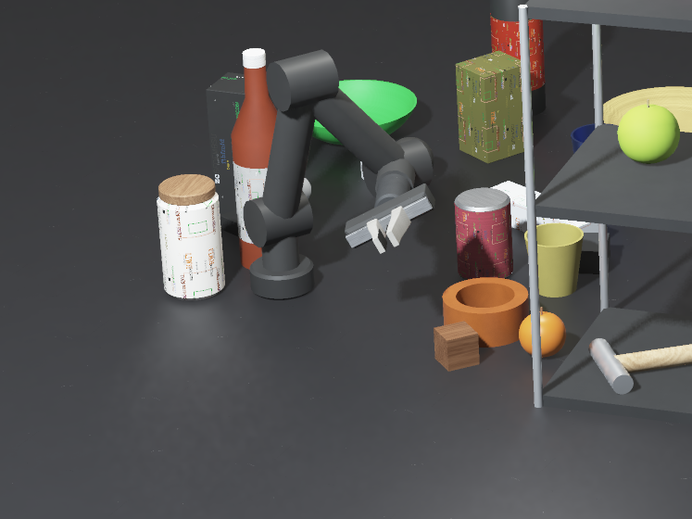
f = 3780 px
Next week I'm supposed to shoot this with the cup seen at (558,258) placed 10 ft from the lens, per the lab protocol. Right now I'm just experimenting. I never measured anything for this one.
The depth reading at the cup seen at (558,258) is 16.2 ft.
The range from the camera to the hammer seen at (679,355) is 15.4 ft.
